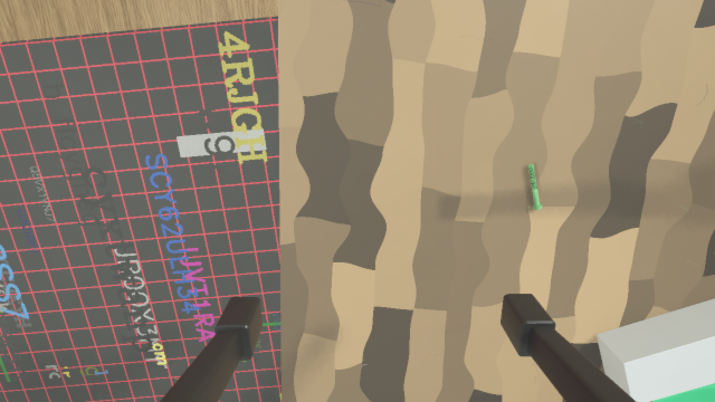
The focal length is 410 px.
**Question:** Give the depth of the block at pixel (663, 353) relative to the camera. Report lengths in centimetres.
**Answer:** 23 centimeters.

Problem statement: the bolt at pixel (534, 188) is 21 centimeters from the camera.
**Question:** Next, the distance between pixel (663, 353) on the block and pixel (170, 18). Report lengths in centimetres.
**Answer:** 108 centimeters.

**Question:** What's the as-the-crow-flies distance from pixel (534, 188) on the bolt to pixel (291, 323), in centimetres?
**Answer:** 15 centimeters.

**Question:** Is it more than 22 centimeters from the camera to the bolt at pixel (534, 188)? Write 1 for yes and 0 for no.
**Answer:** 0

